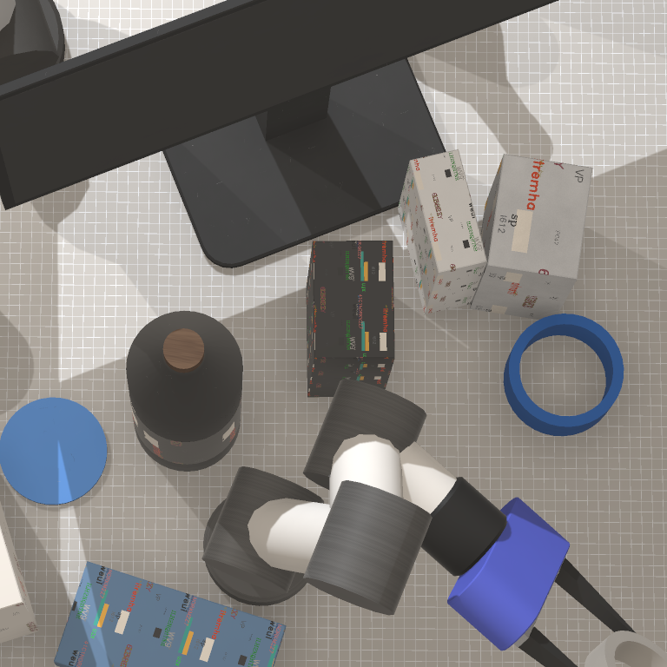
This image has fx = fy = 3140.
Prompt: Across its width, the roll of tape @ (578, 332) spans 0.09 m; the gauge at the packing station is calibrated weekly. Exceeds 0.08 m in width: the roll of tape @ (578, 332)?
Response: yes

